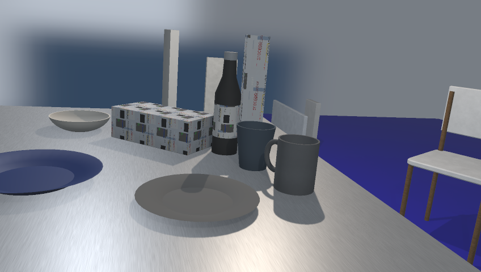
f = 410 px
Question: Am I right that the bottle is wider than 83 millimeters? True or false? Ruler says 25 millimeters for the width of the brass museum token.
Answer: False.

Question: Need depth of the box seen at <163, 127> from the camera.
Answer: 936 millimeters.

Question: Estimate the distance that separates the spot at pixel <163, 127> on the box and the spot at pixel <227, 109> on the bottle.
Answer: 153 millimeters.

